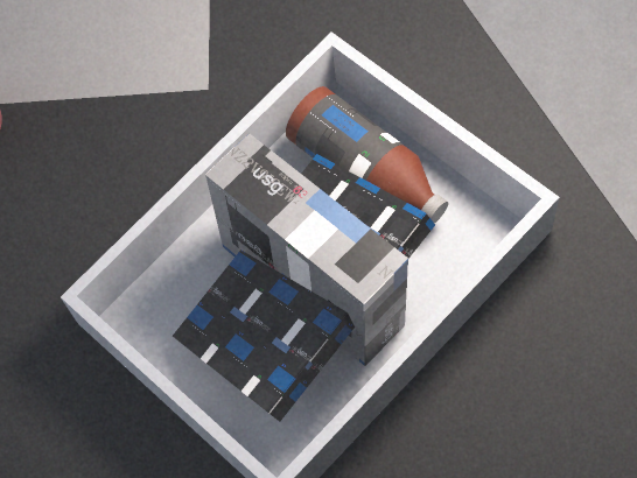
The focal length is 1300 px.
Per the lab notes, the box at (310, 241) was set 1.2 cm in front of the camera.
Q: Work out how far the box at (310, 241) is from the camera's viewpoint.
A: About 1.196 meters, going by the photo. Is 1.2 cm a typo?
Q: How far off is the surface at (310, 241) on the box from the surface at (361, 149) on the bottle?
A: 0.174 meters
